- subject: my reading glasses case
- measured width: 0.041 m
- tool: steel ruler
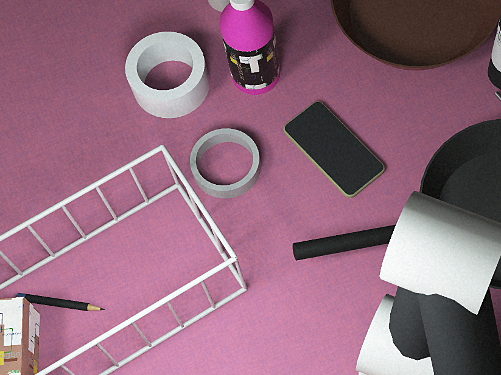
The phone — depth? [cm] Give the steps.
Physical span ≈ 14.1 cm
Opposite edges: (299, 113), (368, 184)
Apparent span = sqrt((368 - 299)^2 + (184 - 113)^2) = 99 px
Focal length ≈ 960 px
Depth = focal length * physical span / apparent span = 960 * 14.1 / 99 = 136.7 cm
